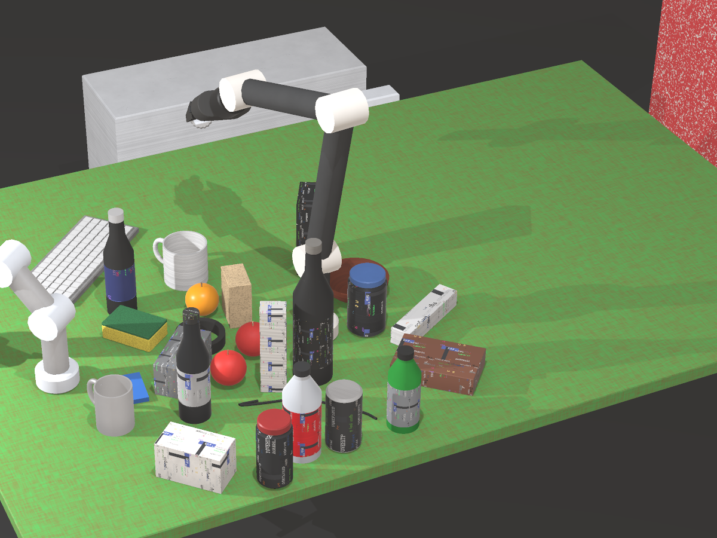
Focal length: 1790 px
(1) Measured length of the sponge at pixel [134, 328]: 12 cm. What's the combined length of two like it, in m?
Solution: 0.24
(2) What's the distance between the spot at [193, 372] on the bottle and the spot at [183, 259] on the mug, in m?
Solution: 0.43
